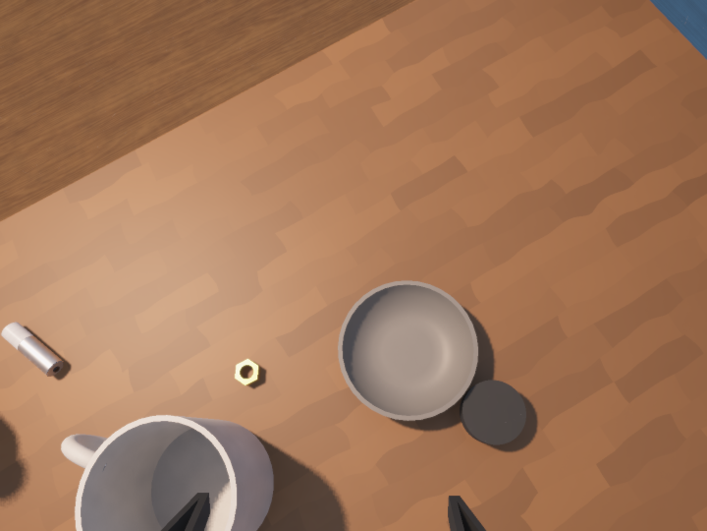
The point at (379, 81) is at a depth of 0.47 m.
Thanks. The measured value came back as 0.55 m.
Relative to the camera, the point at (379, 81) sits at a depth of 0.55 m.
